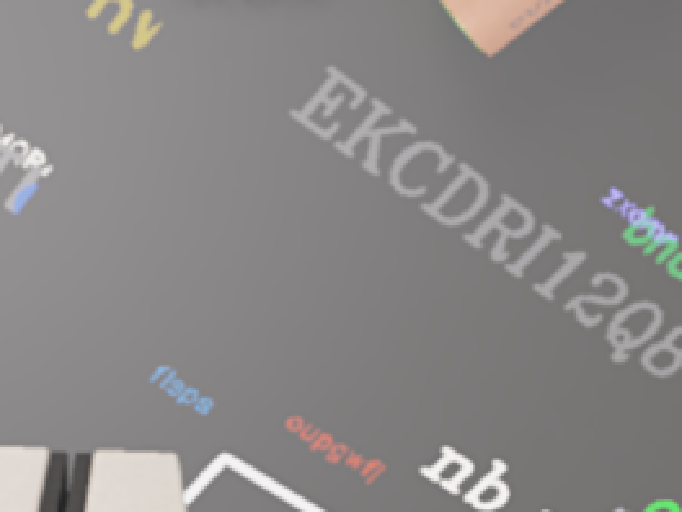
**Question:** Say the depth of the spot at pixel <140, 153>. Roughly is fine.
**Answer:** About 20 centimetres from the camera.

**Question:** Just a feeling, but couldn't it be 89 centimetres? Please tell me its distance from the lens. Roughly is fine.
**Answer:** It's about 20 centimetres away.

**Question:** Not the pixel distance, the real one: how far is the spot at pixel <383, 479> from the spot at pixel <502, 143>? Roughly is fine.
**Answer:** Roughly 6 centimetres in a straight line.

